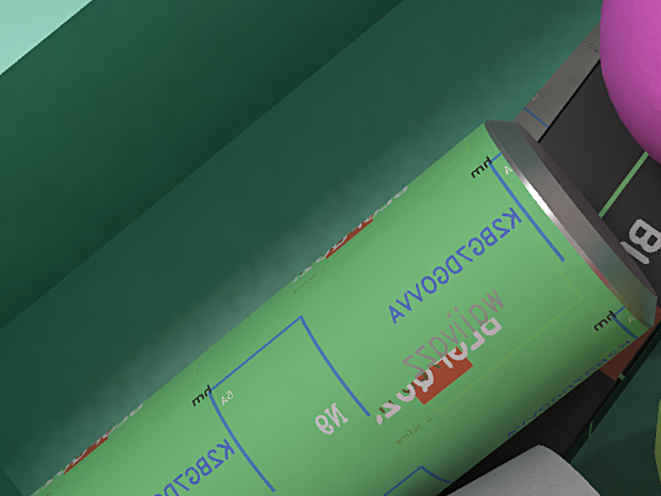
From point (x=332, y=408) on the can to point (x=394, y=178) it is 11.7 cm.
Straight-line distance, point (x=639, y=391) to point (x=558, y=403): 4.5 cm.
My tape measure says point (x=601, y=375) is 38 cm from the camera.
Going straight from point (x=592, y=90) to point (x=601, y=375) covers 6.6 cm.
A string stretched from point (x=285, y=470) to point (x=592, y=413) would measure 8.2 cm.
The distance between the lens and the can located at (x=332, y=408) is 33 cm.
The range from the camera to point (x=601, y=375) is 38 cm.
